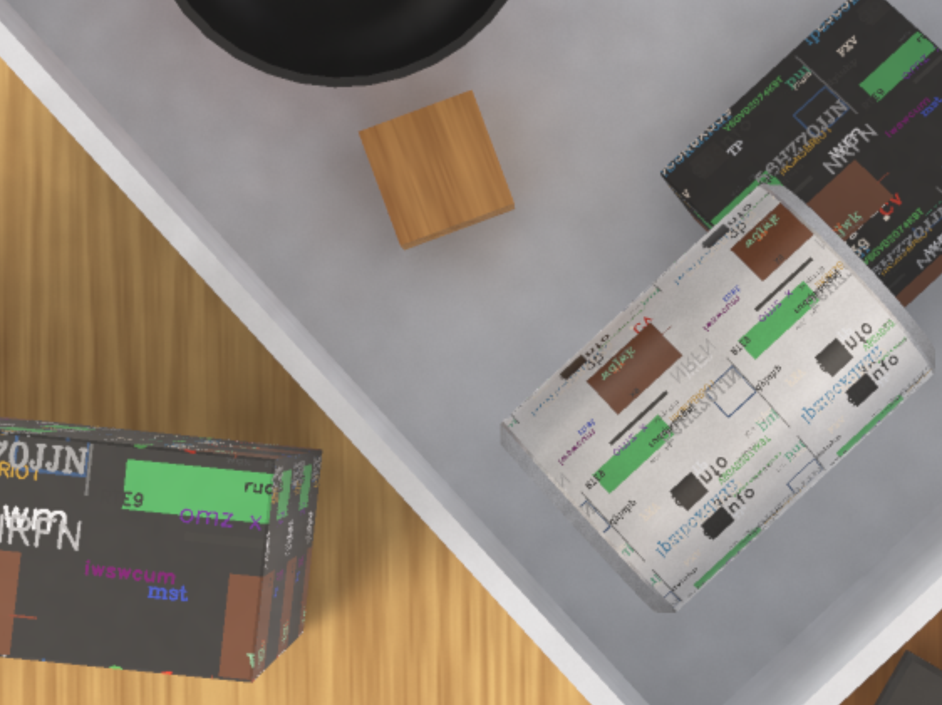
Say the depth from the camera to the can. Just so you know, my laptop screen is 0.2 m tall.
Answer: 1.09 m
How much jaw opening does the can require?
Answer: 0.072 m
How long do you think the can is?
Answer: 0.11 m
